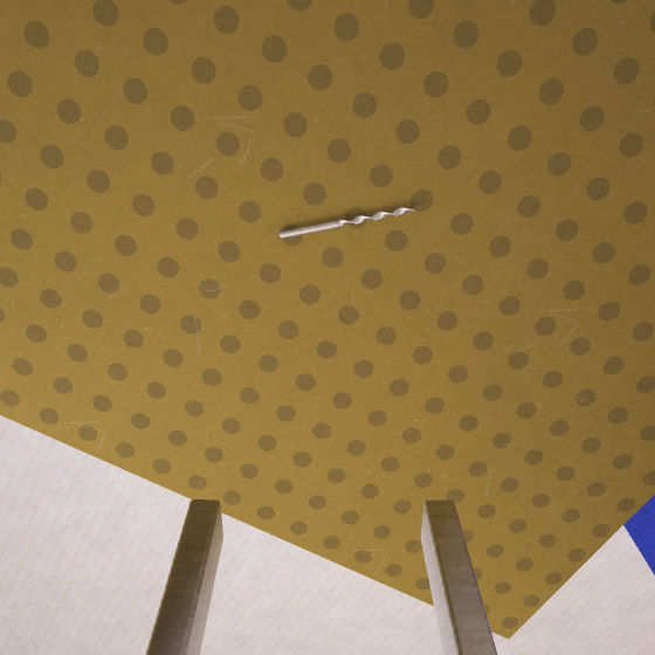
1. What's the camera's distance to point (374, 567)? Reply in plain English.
Estimated at 387mm.
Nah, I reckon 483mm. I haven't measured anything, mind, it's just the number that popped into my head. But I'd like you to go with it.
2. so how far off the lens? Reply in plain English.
I'd estimate 387mm.
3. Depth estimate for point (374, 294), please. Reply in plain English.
Around 310mm.
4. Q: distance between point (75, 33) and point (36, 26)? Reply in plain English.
Roughly 17mm.
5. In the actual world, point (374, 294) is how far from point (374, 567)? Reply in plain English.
roughly 189mm
